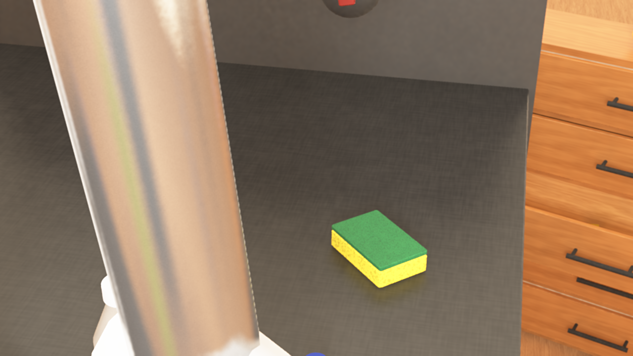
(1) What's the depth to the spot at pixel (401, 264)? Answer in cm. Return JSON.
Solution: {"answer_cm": 102.3}
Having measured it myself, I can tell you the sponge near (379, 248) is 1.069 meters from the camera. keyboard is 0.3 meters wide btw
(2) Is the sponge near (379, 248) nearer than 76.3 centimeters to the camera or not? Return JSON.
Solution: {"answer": false}
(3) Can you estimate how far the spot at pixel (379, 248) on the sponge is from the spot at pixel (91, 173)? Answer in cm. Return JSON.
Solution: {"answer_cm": 62}
